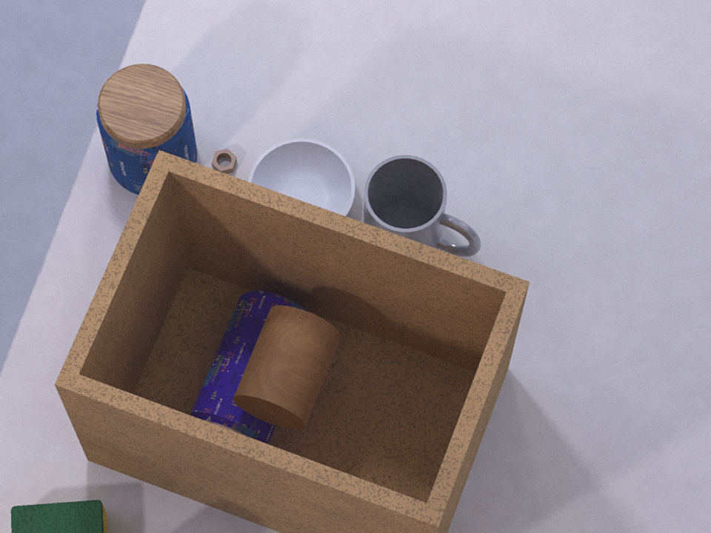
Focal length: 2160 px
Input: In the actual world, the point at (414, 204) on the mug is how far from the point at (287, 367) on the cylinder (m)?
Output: 0.24 m
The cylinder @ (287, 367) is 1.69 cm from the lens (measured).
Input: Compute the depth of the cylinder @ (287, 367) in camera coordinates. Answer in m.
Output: I think there's been a mix-up: it looks like 1.69 m, not 1.69 cm.
